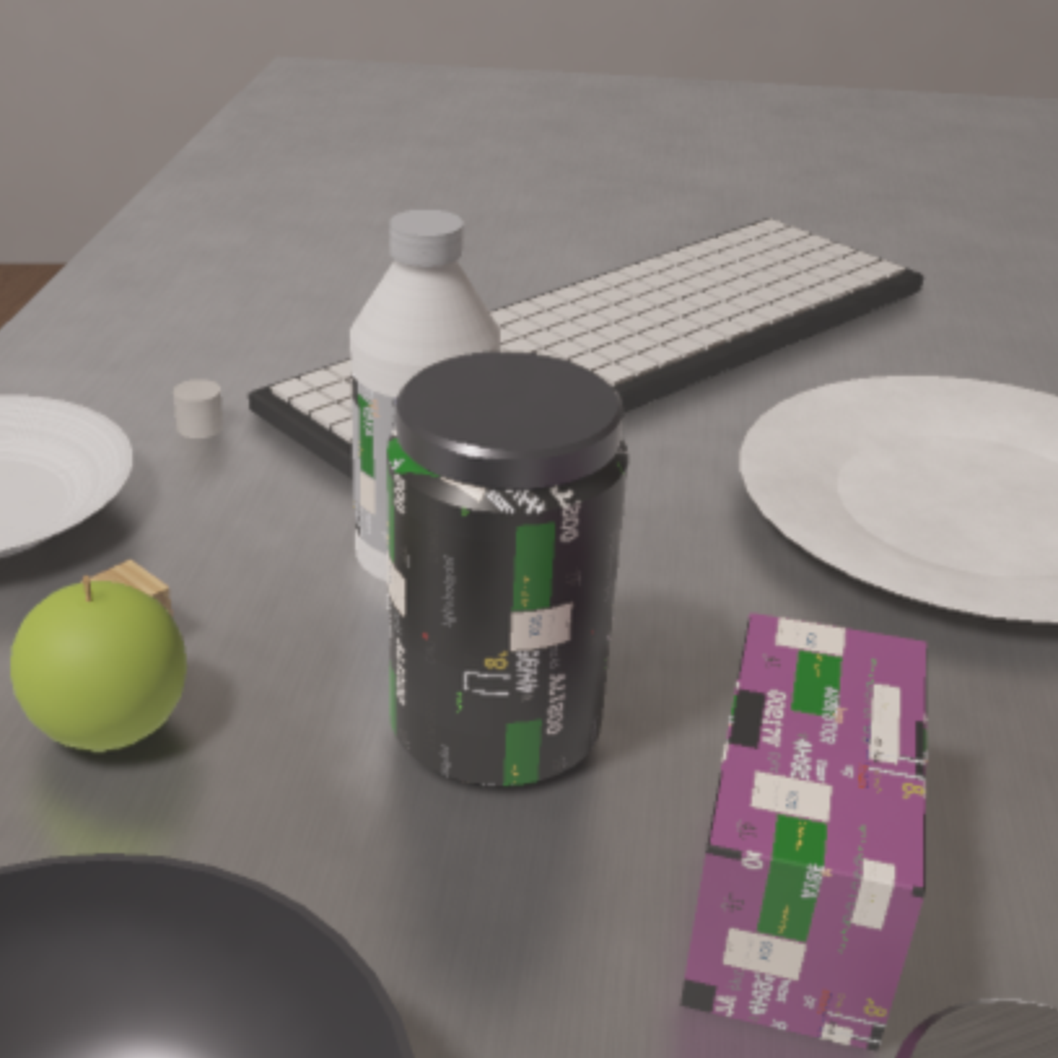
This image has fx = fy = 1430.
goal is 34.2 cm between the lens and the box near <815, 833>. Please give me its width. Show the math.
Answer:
Depth: about 42.2 cm
Endpoints: (713, 812), (924, 850)
Size in the image = sqrt((924 - 713)^2 + (850 - 812)^2) = 214 px
Real size = depth * size in the image / focal length = 42.2 * 214 / 1430 = 6.3 cm
